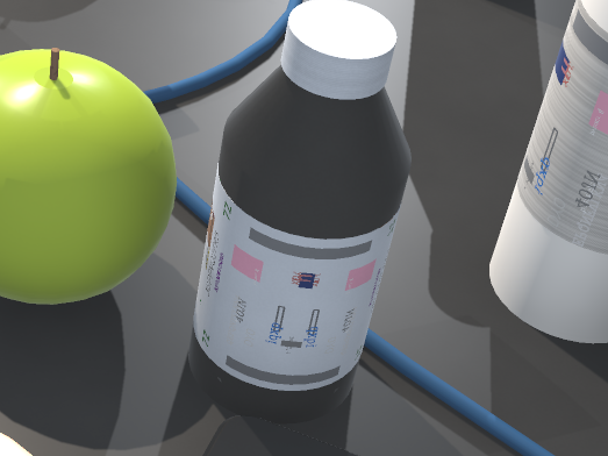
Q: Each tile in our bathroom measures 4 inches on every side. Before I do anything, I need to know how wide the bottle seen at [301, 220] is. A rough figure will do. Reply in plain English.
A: roughly 2 inches
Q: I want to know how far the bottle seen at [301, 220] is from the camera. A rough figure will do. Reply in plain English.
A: It's 17 inches away.
